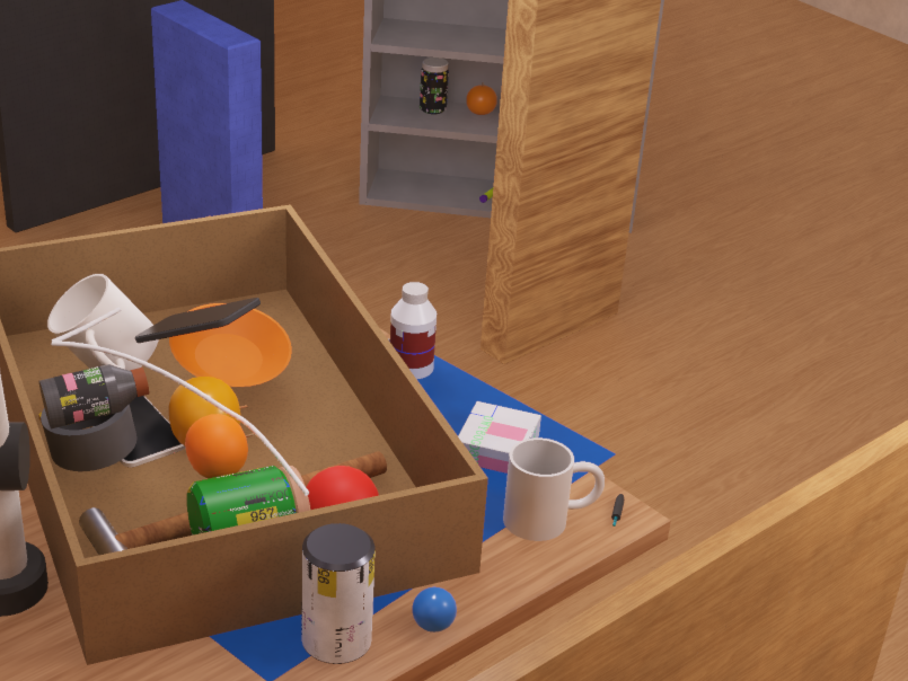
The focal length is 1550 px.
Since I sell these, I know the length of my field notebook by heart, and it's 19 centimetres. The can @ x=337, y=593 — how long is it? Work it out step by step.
Depth: about 142.6 cm
Edge pixels: (338, 523), (338, 663)
Size in the image = 663 - 523 = 140 px
Actual size = depth * size in the image / focal length = 142.6 * 140 / 1550 = 12.9 cm
